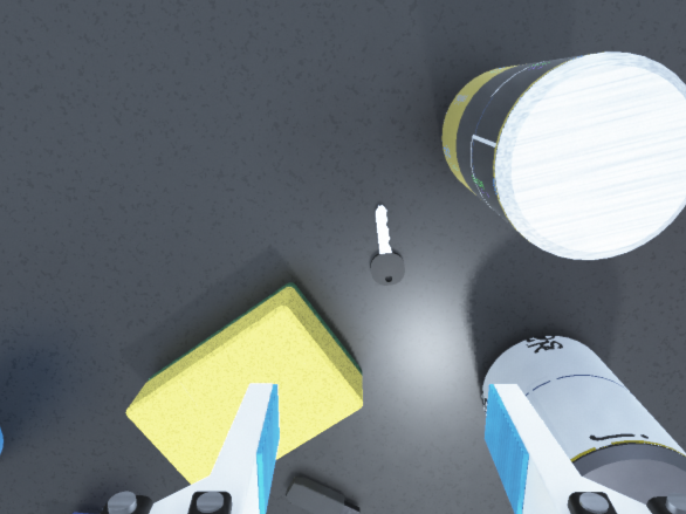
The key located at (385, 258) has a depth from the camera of 30.6cm.
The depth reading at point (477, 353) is 32.5cm.
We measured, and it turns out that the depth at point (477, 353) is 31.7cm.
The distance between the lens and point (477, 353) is 31.7cm.
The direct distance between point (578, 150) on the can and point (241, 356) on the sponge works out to 18.7cm.
